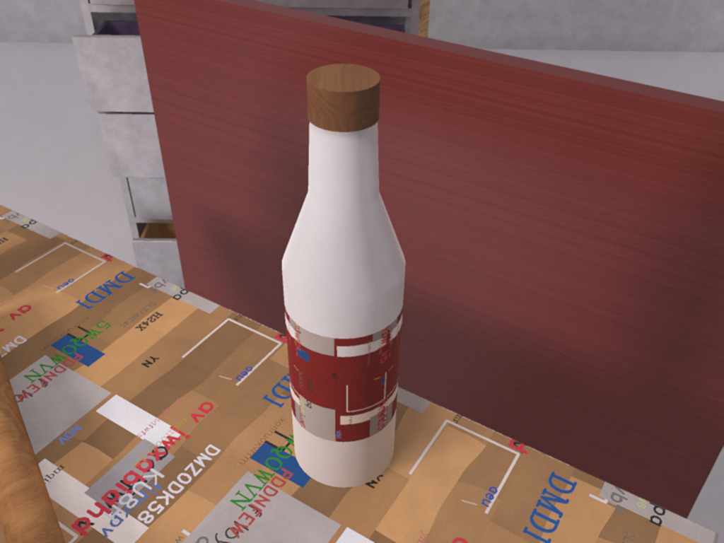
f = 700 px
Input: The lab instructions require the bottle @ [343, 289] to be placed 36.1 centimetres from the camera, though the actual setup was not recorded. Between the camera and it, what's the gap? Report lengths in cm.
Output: approx. 31.5 centimetres
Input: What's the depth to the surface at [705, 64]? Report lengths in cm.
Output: approx. 292.5 centimetres
